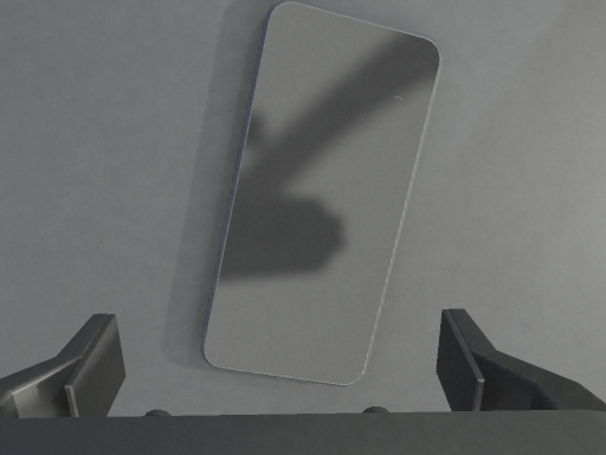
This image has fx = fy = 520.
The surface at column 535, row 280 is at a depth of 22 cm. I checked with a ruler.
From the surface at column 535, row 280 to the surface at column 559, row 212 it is 3 cm.
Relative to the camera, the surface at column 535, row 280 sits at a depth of 22 cm.
